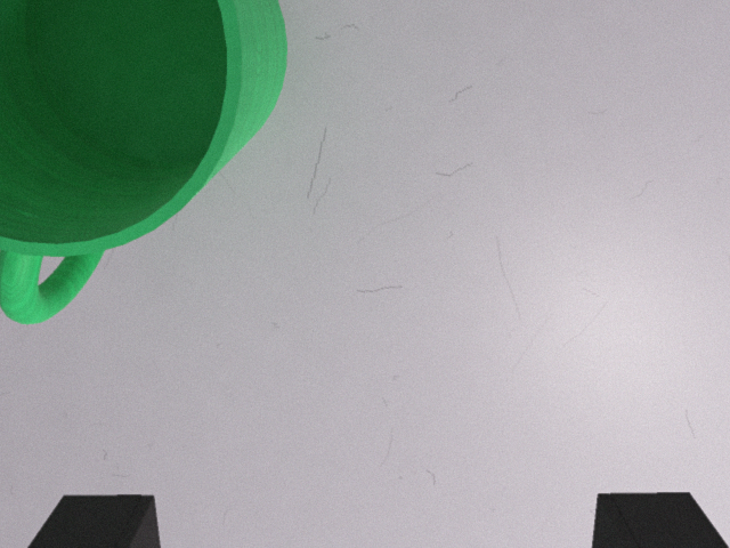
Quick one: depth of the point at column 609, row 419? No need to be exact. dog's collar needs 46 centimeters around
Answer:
The camera is 30 centimeters from the point at column 609, row 419.
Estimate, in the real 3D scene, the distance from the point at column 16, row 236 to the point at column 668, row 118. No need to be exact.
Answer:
I'd say 22 centimeters.
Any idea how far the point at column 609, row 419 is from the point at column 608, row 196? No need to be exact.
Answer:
roughly 10 centimeters
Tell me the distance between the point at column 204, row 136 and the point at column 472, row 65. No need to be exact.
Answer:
Estimated: 10 centimeters.
